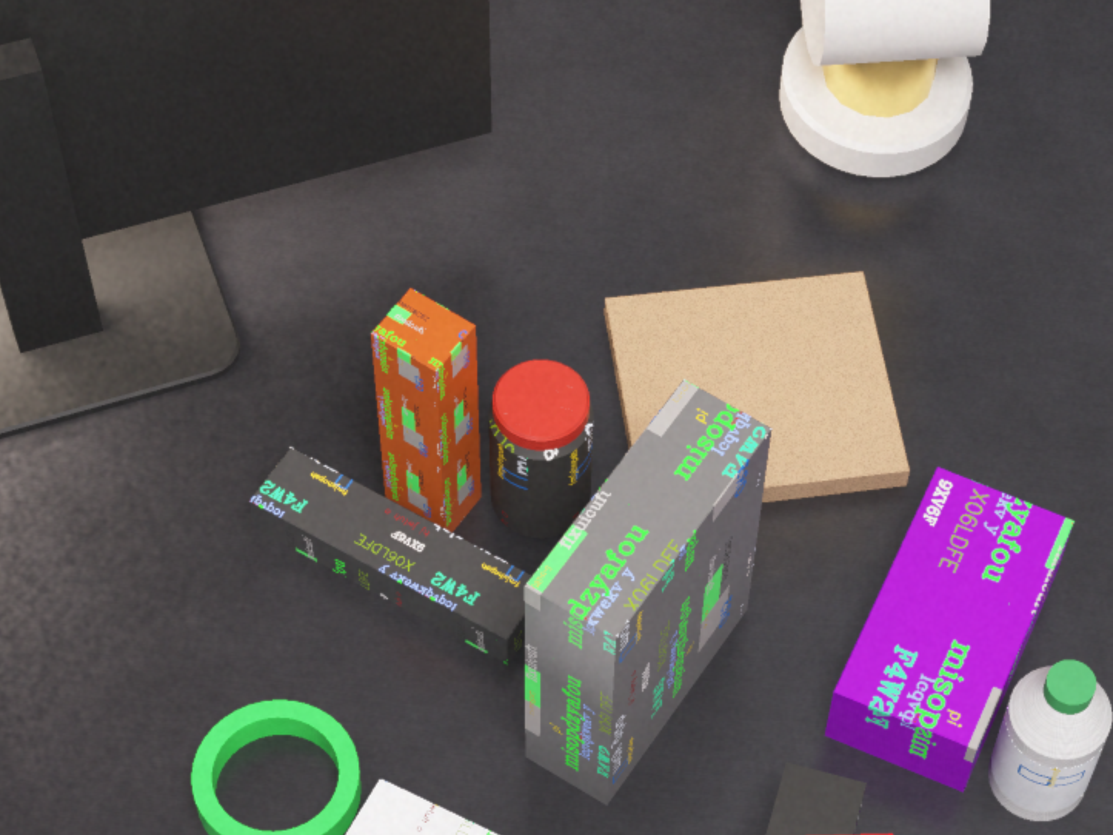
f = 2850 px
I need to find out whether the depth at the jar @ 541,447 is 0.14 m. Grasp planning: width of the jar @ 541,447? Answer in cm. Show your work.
Distance from the camera ≈ 176.5 cm
Edge pixels: (490, 448), (591, 448)
Size in the image = 591 - 490 = 101 px
Actual size = distance from the camera × size in the image / focal length = 176.5 × 101 / 2850 = 6.3 cm
